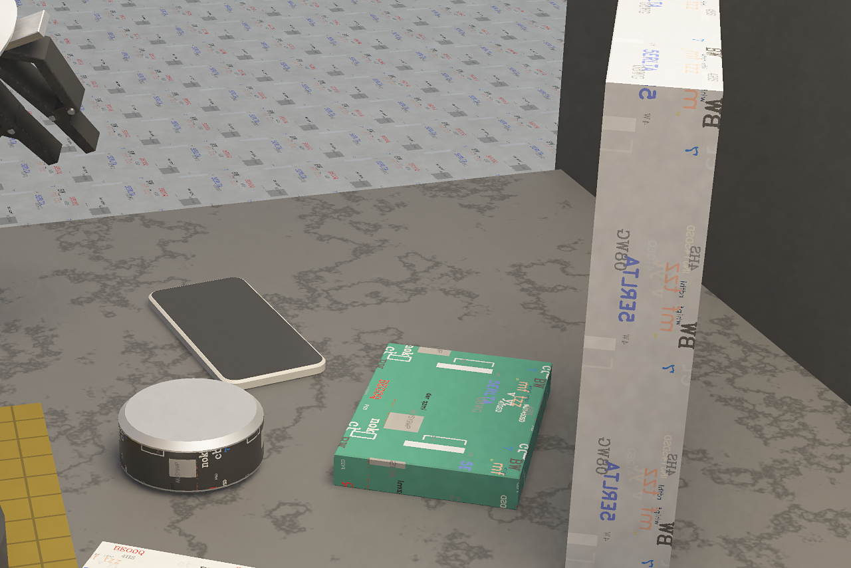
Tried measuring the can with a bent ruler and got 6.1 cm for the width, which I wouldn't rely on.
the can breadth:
8.3 cm
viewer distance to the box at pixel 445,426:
103.1 cm
